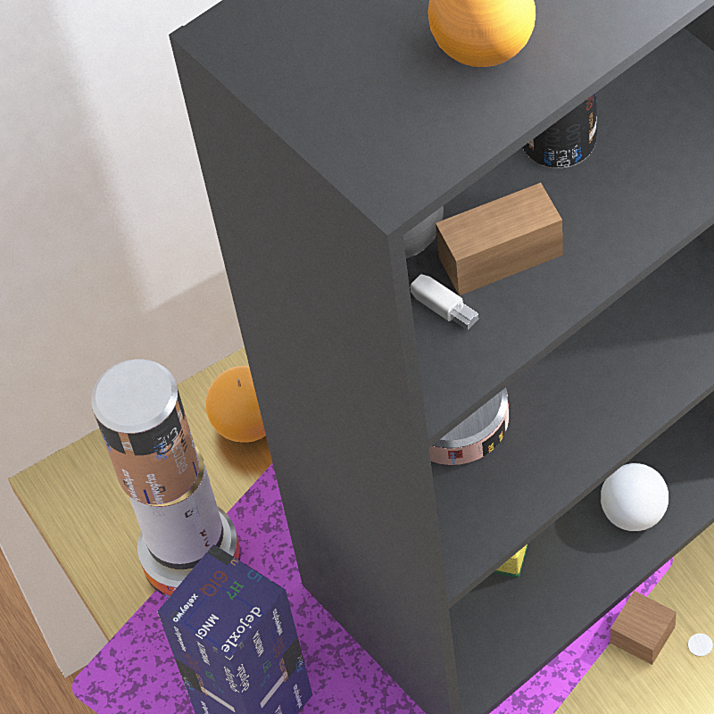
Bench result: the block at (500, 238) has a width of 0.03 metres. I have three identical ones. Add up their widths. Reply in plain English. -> Going by the figure you gave, it's 0.09 metres.
